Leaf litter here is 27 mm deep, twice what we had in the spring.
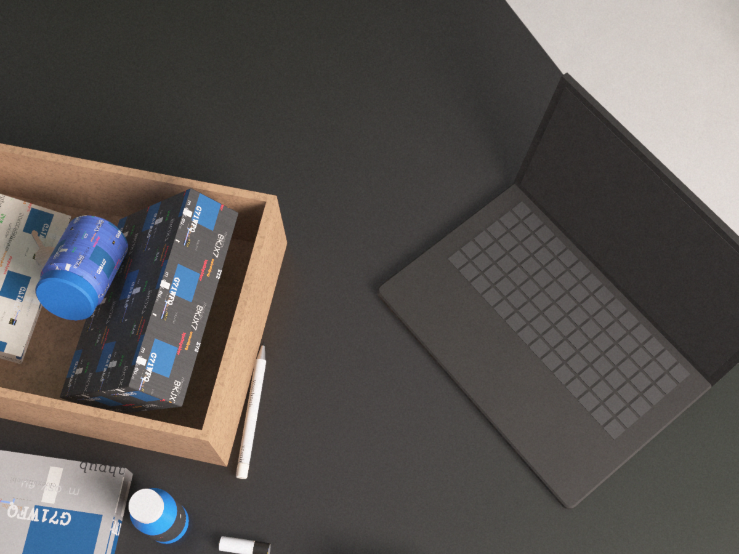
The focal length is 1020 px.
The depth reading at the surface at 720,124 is 2143 mm.
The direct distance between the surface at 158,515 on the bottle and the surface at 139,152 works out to 455 mm.
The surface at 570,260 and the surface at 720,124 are 1170 mm apart.
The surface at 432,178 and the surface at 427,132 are 62 mm apart.
